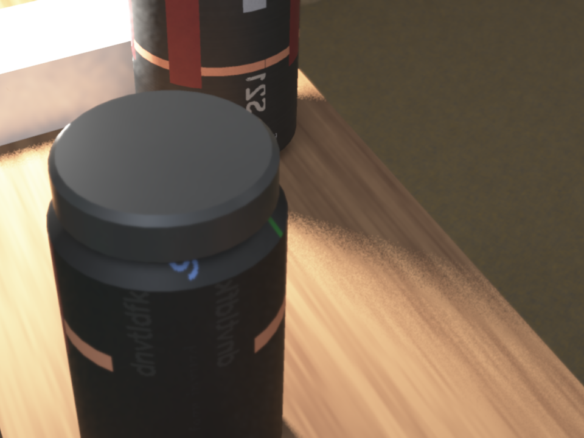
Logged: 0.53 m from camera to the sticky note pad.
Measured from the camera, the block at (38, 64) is 0.45 m away.
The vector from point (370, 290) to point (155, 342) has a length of 0.15 m.
